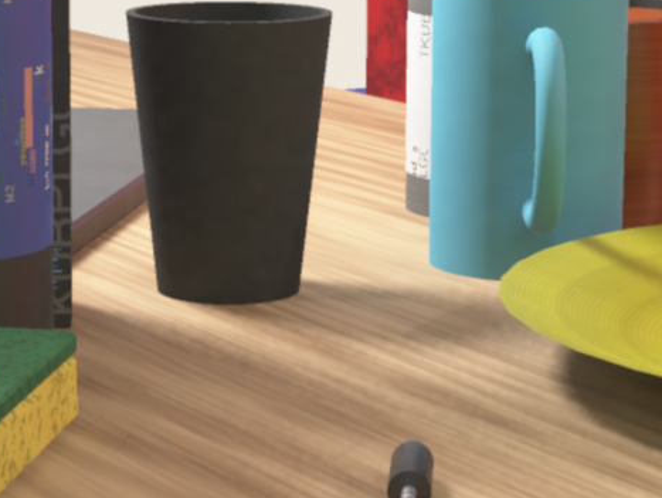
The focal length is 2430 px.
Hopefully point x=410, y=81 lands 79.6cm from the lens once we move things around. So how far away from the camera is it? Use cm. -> Around 93.6cm.
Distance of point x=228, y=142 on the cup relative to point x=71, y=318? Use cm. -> Around 7.5cm.
